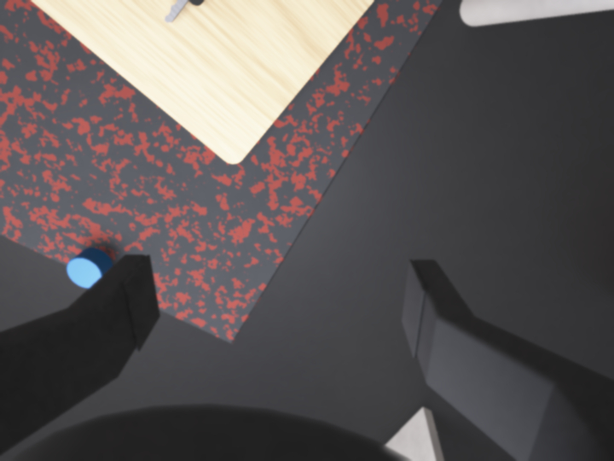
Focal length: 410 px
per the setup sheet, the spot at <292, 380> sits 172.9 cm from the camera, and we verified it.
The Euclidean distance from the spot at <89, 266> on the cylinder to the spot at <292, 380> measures 147.2 cm.
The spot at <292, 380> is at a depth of 172.9 cm.
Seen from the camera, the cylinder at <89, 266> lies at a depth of 39.5 cm.
